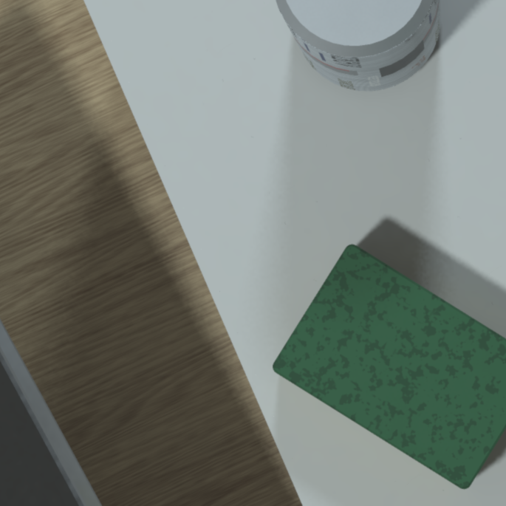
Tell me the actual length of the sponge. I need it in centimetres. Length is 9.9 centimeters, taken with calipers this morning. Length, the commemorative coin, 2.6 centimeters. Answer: It's 9.9 centimeters long.
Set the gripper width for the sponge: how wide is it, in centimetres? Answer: 6.4 centimeters wide.
